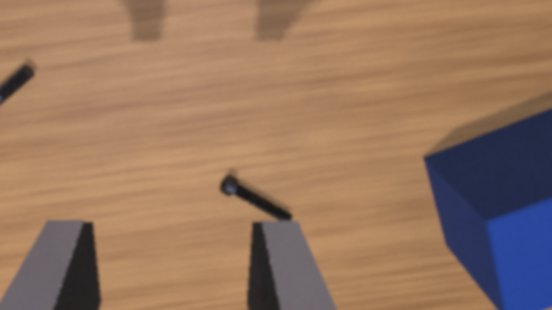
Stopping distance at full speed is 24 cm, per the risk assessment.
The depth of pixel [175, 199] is 22.3 cm.
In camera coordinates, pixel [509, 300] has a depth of 21.2 cm.
